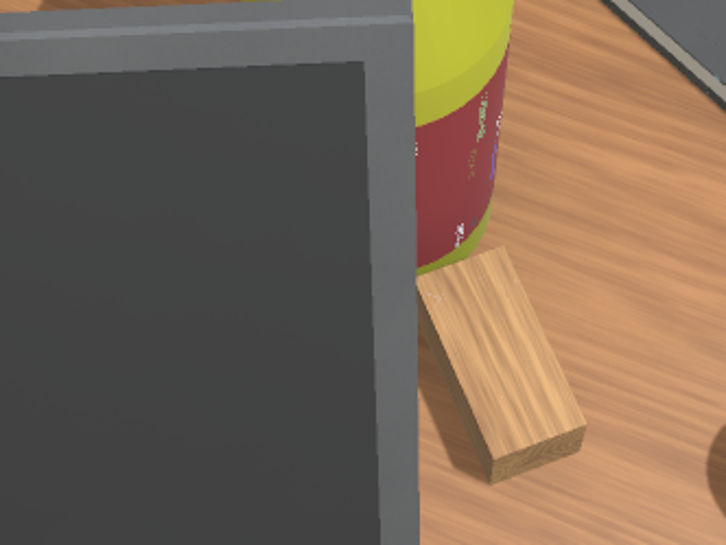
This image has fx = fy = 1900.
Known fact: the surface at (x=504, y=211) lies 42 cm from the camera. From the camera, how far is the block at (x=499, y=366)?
38.7 cm
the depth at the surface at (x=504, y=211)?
42 cm
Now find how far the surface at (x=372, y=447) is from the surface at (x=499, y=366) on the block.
7.3 cm
